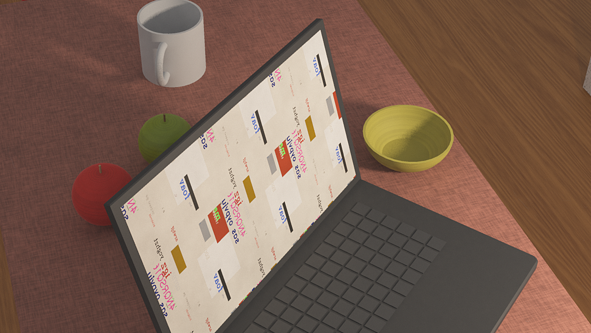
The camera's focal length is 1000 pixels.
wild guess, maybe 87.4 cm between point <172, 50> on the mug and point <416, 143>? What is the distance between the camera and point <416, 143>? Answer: 122.1 cm
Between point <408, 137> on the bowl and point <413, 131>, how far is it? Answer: 1 cm
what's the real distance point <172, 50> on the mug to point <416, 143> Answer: 32.8 cm
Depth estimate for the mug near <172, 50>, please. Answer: 126.2 cm
